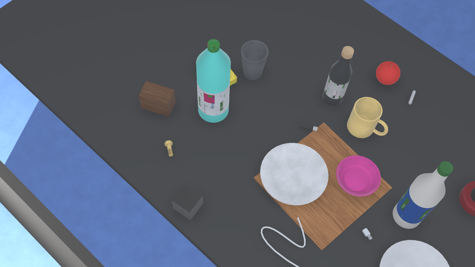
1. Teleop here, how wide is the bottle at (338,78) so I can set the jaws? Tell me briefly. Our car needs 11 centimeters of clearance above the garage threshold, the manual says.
Probably around 6 centimeters.
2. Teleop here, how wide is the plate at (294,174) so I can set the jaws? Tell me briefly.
18 centimeters wide.
